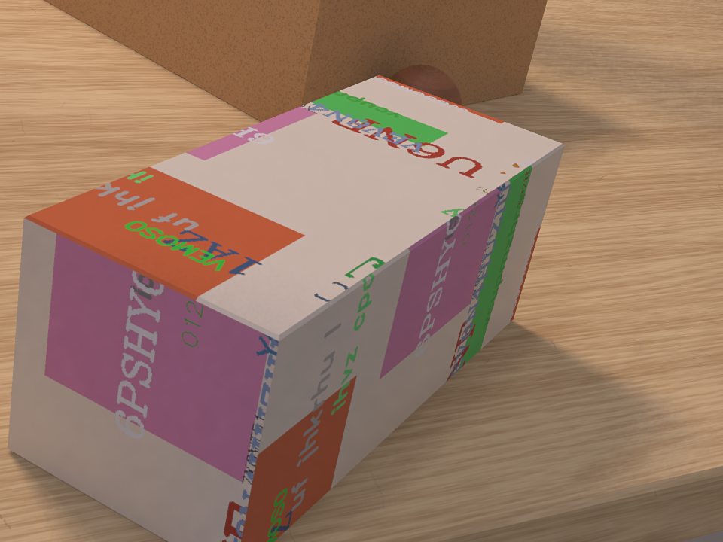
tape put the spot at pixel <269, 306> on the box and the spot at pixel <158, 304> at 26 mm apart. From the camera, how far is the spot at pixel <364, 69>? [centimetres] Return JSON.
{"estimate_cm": 56.4}

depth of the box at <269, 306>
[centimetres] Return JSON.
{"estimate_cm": 27.2}

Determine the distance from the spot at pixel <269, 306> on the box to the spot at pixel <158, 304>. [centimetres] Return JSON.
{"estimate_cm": 2.6}

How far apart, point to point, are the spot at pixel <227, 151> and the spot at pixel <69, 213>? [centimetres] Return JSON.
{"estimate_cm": 6.5}

